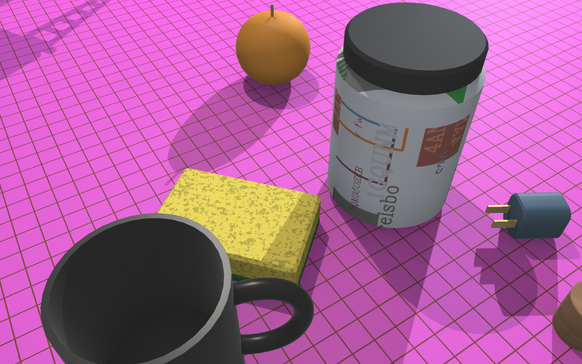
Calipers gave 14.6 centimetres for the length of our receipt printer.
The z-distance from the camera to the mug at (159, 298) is 27.7 centimetres.
